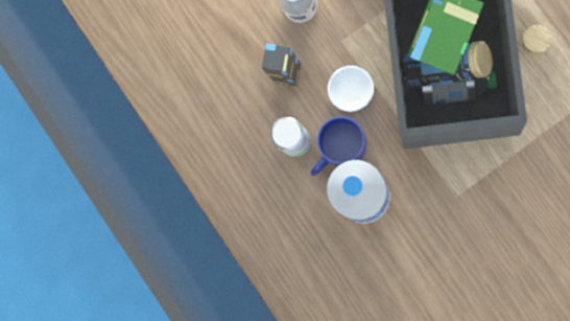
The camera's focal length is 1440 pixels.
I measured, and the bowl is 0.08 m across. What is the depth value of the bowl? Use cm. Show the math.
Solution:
Actual span = 8.0 cm, as given
Endpoints: (328, 88), (373, 88)
Span in pixels = 373 - 328 = 45 px
Depth = focal length * actual span / span in pixels = 1440 * 8.0 / 45 = 256.0 cm
